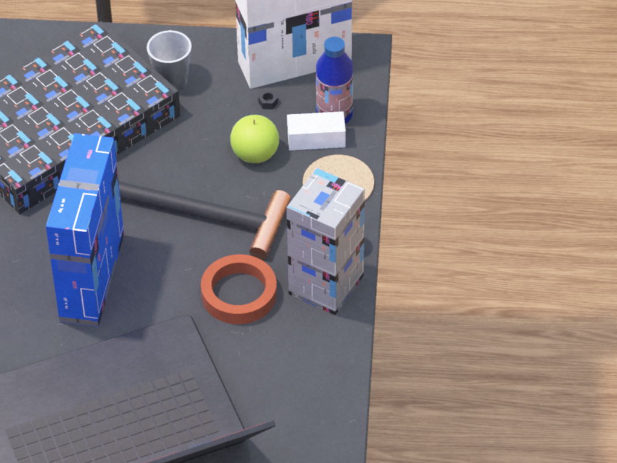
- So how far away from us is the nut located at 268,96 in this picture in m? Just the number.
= 3.63
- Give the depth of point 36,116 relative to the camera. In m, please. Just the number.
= 3.54
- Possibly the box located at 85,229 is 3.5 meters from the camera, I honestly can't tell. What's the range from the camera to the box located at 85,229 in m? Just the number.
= 3.21
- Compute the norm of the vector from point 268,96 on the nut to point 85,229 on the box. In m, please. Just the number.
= 0.53
